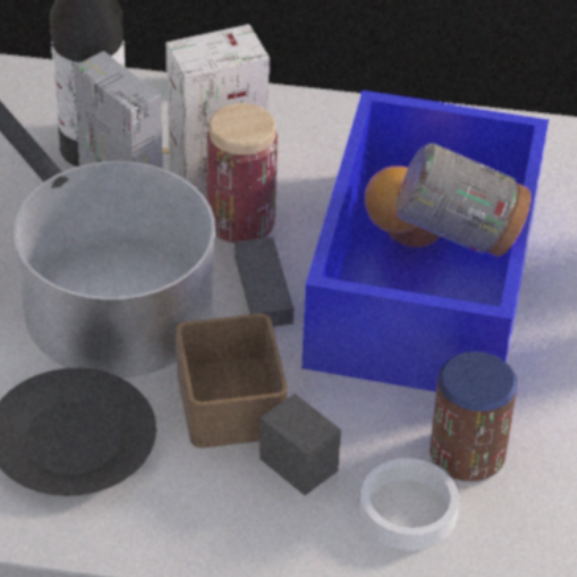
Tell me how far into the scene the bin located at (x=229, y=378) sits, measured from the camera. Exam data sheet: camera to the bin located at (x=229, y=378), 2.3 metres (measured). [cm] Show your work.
Depth: about 230.0 cm, as given
There's nothing to calculate: the depth is 230.0 cm.
